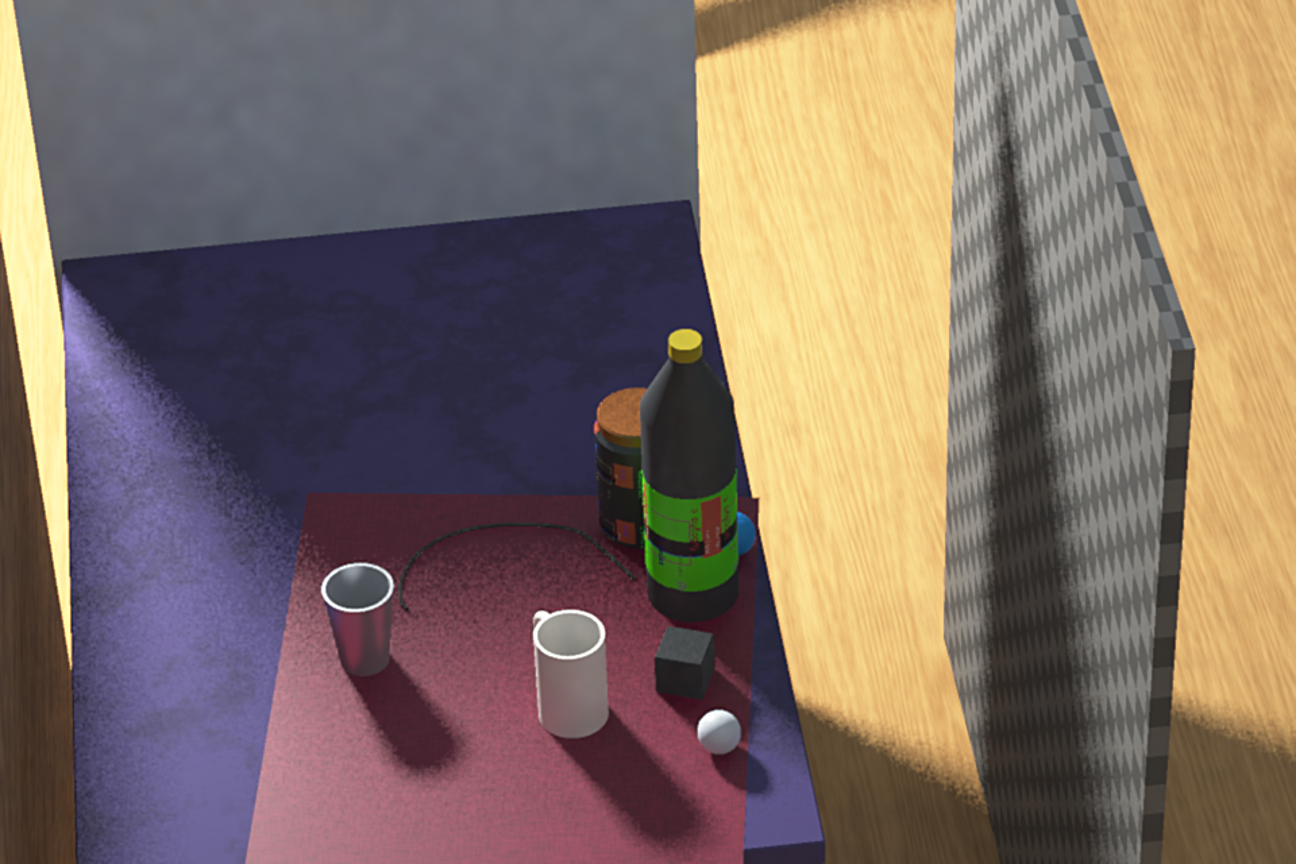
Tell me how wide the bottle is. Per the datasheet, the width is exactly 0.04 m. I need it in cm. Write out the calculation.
Physical size = 4.0 cm (as stated)
So the width is 4.0 cm.
